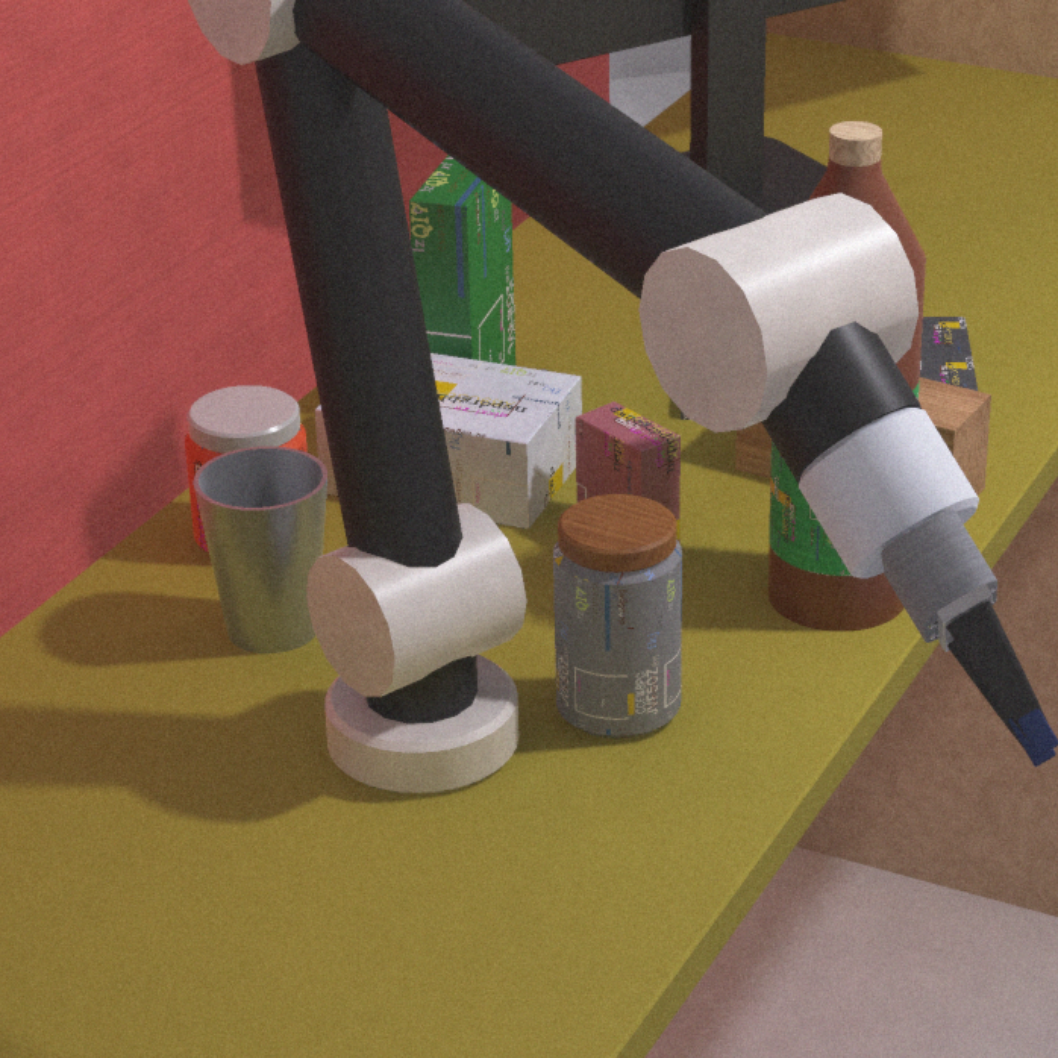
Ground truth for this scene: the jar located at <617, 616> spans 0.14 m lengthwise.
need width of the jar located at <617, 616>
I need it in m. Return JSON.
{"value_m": 0.07}
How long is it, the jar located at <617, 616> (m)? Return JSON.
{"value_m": 0.14}
